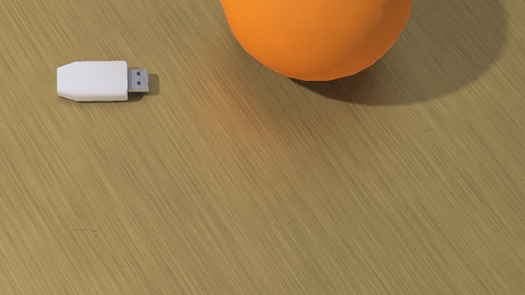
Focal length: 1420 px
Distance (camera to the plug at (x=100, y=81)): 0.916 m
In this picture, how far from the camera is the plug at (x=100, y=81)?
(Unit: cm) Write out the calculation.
Depth ≈ 91.6 cm (given)
No estimate is needed, so the answer is 91.6 cm.
